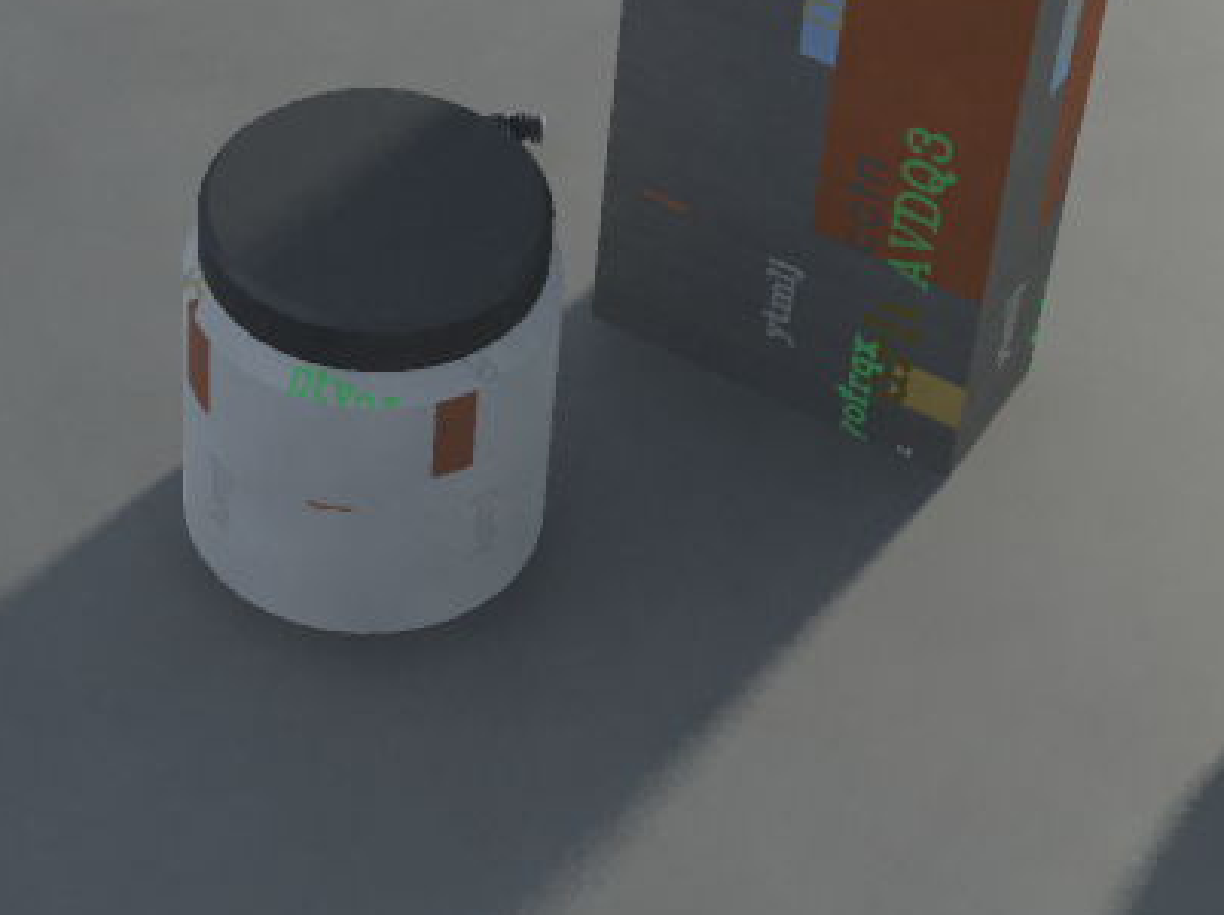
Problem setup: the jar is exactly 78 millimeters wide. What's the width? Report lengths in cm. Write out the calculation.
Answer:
True size ≈ 7.8 cm (your figure)
So the width is 7.8 cm.
